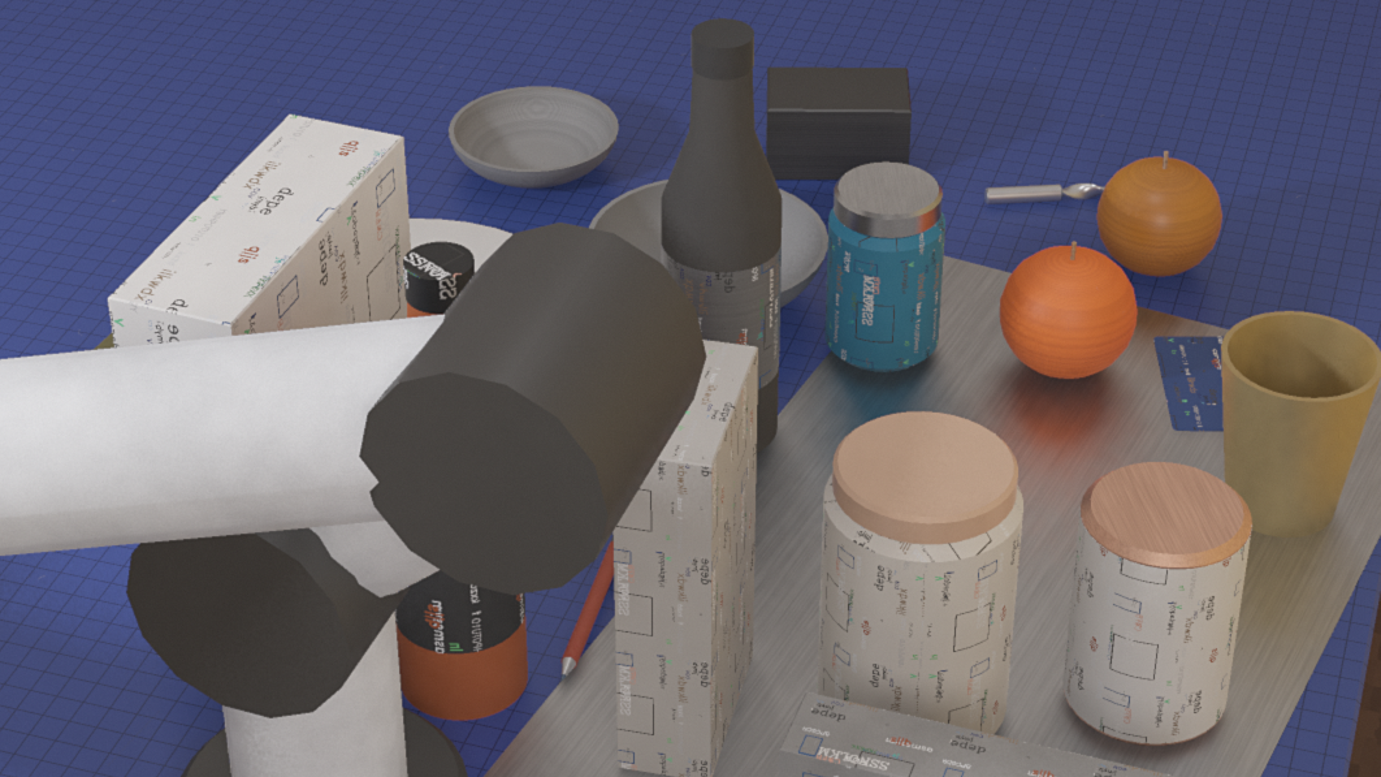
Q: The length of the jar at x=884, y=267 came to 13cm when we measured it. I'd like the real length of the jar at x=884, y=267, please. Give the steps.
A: Actual size = 13.0 cm, as given
No estimate is needed, so the answer is 13.0 cm.
